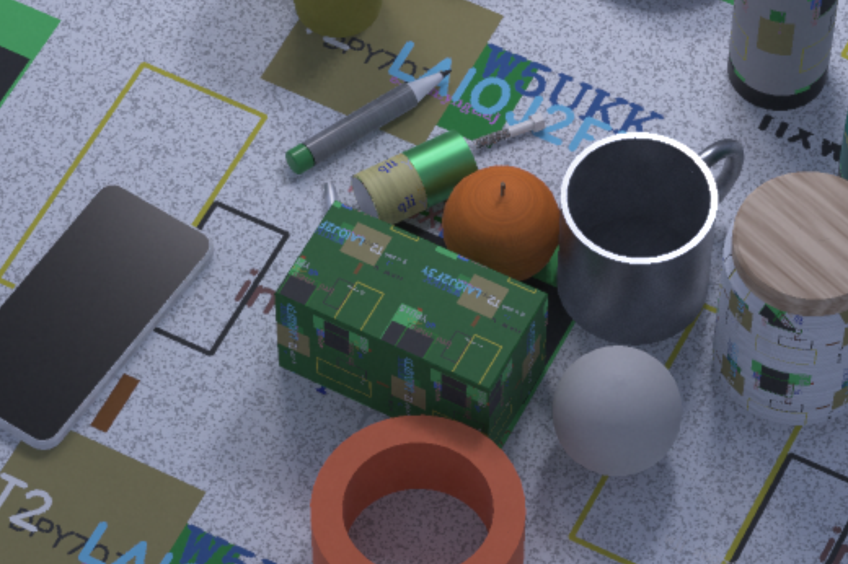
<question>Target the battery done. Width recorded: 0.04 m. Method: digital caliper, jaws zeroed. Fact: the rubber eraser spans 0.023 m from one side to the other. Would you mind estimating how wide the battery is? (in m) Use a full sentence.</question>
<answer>For the battery, the width is 0.04 m.</answer>
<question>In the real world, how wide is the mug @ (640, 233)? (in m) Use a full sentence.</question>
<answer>Edge to edge, the mug @ (640, 233) spans 0.1 m.</answer>
